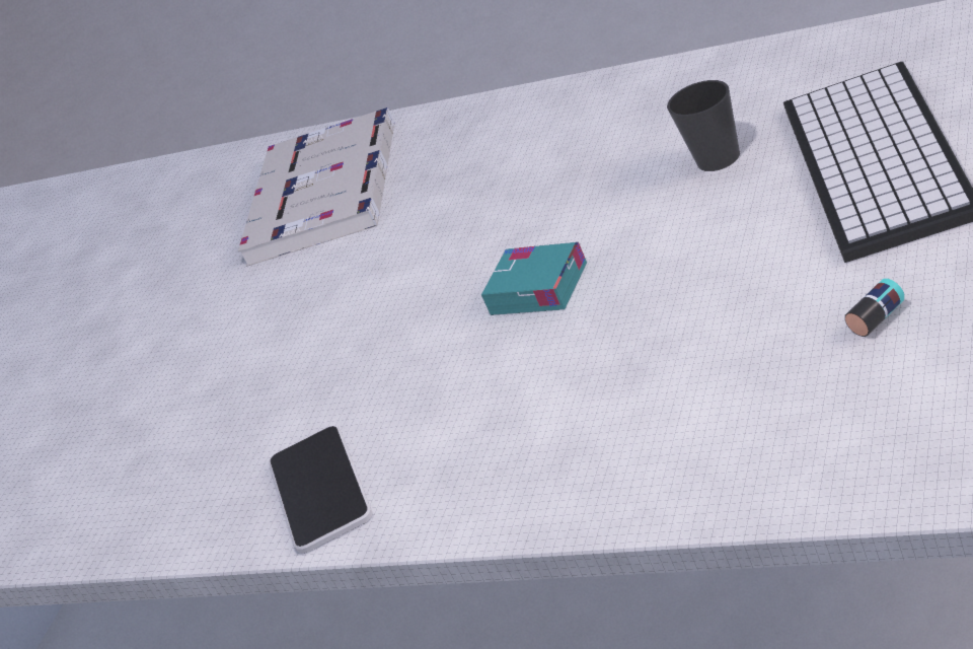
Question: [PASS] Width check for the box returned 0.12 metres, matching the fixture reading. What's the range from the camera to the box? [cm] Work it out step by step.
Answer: Actual span = 12.0 cm (your figure)
Opposite edges: (487, 282), (579, 275)
Span in pixels = √((579 − 487)² + (282 − 275)²) = 92 px
Focal length ≈ 1610 px
Distance from the camera = focal length × actual span / span in pixels = 1610 × 12.0 / 92 = 210.0 cm
